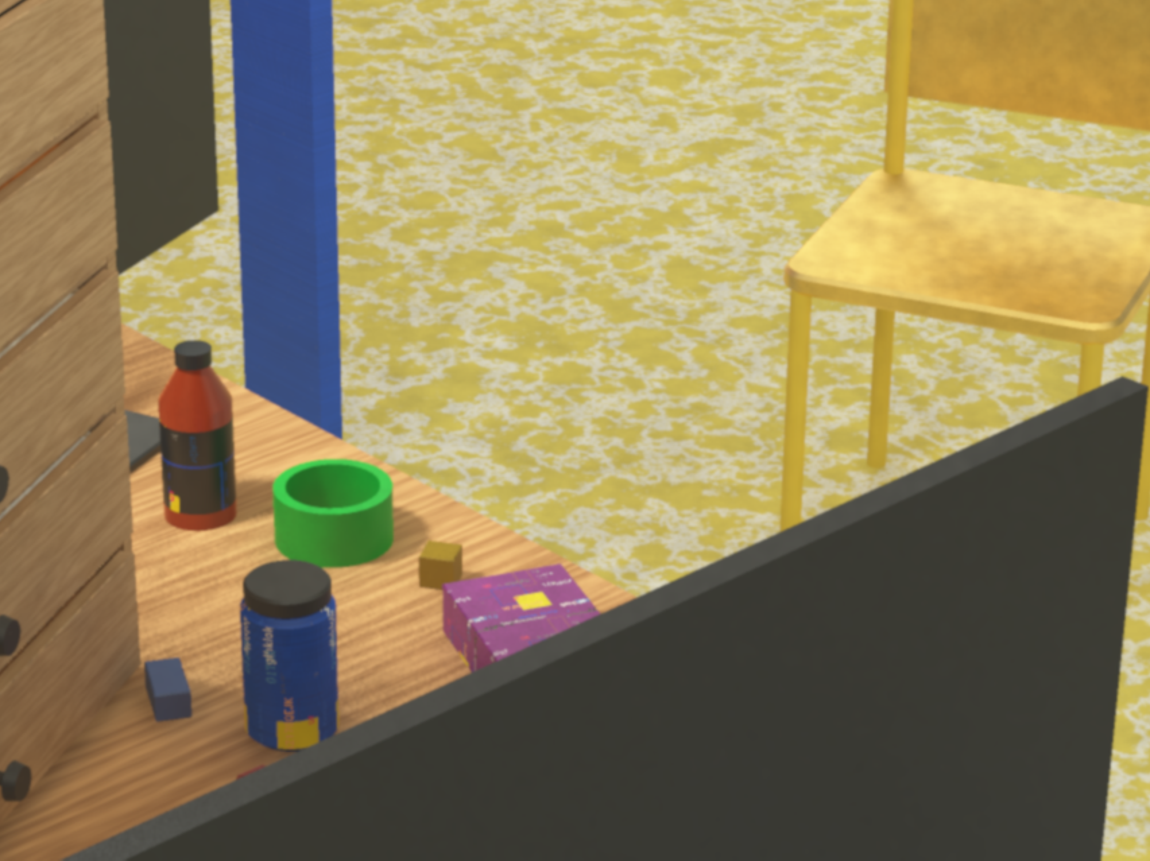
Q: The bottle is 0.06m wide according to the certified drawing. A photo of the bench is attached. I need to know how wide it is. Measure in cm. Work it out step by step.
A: Actual size = 6.0 cm (given)
Answer: 6.0 cm
